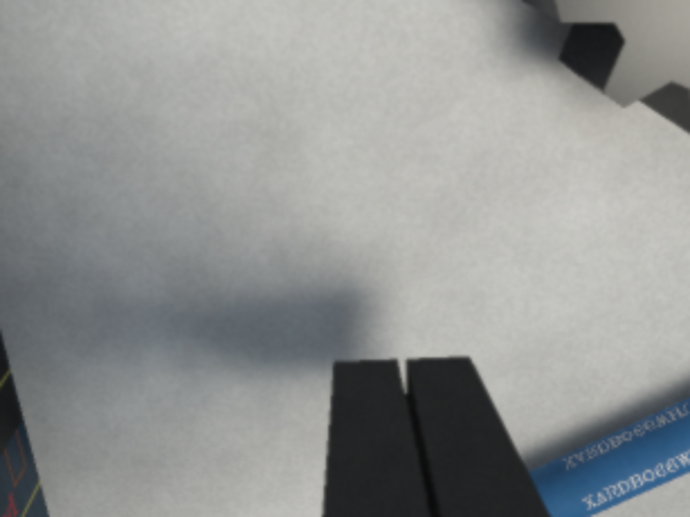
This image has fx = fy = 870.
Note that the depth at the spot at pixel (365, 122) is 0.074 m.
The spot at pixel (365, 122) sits 0.074 m from the camera.
